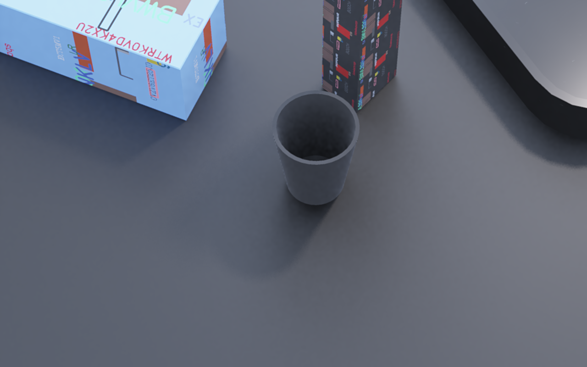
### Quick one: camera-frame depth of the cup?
1.29 meters

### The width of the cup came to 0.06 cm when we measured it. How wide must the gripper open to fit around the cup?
Roughly 0.06 meters. The 0.06 cm figure must have the wrong number or unit.

